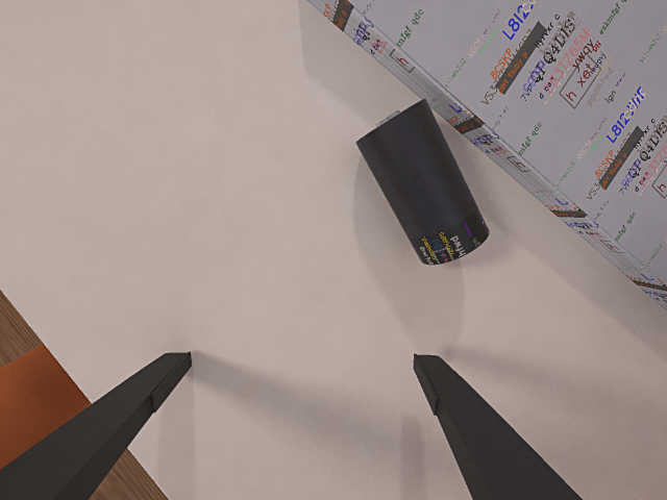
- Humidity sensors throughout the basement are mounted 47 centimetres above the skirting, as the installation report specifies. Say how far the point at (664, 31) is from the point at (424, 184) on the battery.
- roughly 11.8 centimetres
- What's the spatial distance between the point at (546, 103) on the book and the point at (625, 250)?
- roughly 7.1 centimetres
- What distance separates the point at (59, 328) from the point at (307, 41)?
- roughly 13 centimetres
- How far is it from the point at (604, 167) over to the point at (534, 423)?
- roughly 11.9 centimetres
